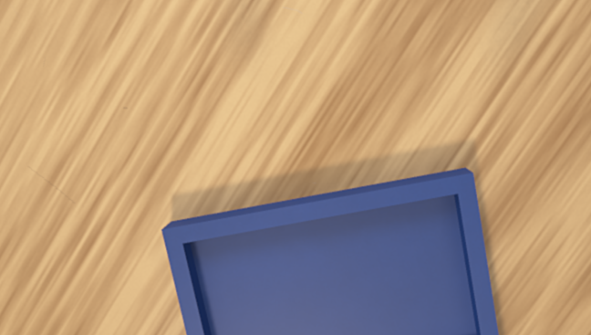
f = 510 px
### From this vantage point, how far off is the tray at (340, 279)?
19 centimeters

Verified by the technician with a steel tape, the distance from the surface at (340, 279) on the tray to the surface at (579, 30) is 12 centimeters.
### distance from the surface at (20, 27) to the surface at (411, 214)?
15.2 centimeters

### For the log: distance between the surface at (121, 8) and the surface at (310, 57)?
6.7 centimeters

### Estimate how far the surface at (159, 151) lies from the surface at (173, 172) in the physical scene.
0.9 centimeters

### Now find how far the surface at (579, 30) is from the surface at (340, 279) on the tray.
12 centimeters

